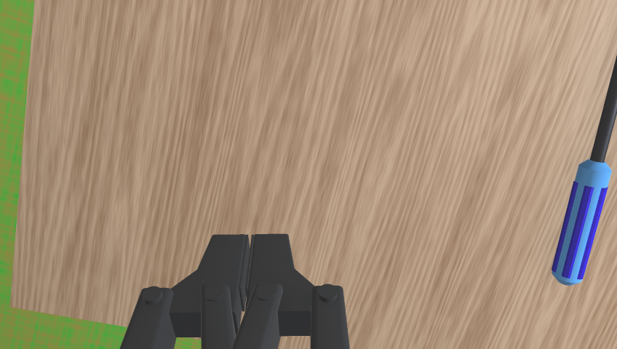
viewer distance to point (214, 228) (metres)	0.212
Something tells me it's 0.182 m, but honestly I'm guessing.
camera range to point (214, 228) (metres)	0.212
